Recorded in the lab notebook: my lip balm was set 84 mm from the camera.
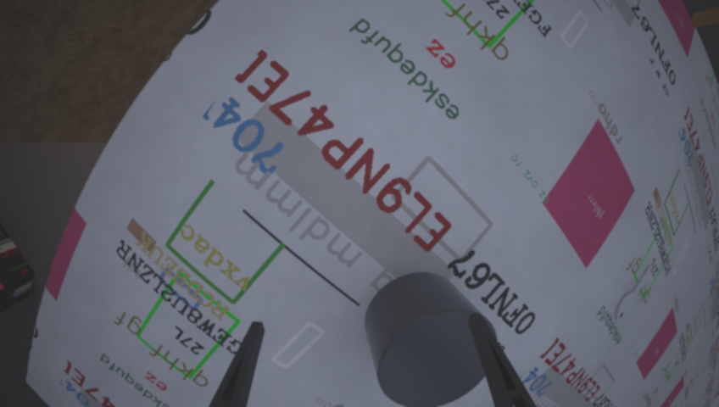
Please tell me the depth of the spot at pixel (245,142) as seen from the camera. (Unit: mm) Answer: About 122 mm
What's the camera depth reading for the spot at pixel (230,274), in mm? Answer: About 130 mm
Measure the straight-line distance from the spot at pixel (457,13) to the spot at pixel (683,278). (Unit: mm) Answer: About 320 mm
